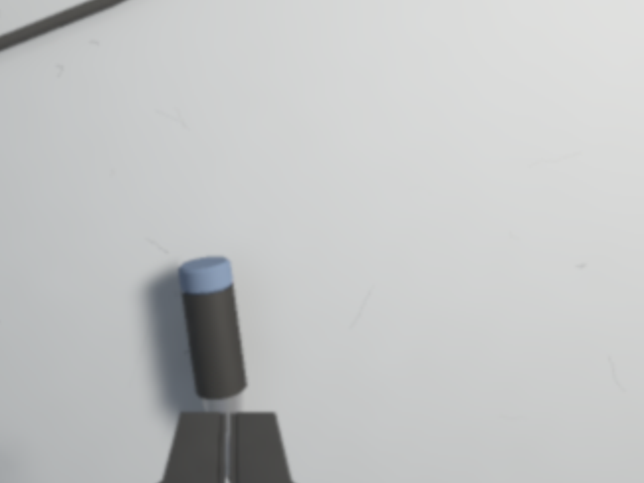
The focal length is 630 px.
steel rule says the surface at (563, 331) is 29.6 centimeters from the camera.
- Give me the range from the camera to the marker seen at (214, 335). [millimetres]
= 262
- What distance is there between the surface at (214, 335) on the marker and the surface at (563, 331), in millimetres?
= 151
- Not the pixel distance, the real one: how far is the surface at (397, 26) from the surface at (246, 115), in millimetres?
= 73
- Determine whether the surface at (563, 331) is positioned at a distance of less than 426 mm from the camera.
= yes
